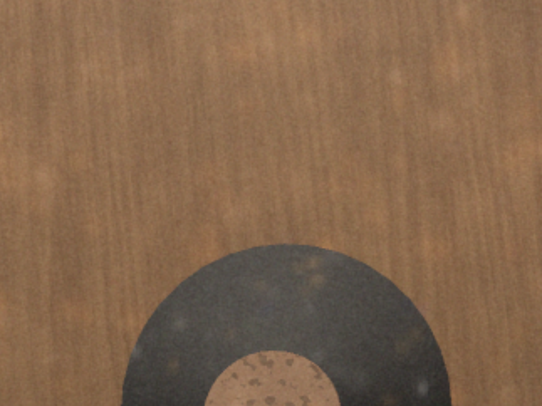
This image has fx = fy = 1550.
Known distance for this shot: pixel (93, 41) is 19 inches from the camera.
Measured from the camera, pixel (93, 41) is 19 inches away.
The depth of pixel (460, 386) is 18 inches.
